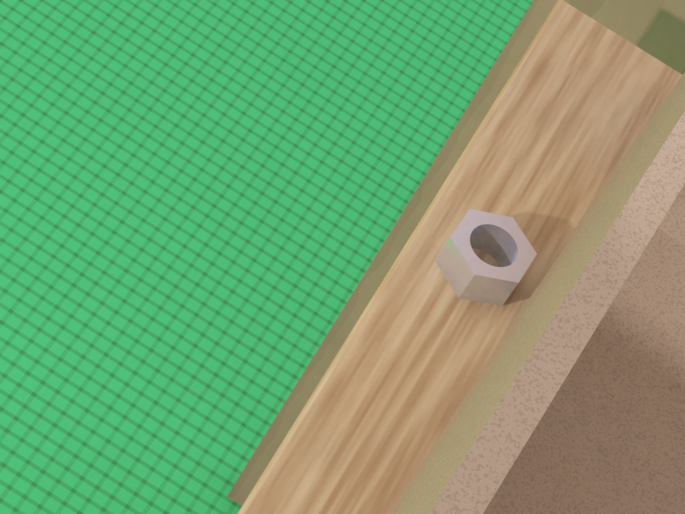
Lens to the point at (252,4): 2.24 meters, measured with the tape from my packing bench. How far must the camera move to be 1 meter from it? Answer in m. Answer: That comes to 1.24 meters.
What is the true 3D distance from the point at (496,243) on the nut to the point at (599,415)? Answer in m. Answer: I get 0.1 meters.
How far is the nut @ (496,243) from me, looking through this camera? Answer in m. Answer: That's 1.11 meters.
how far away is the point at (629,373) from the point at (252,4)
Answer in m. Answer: I get 1.21 meters.
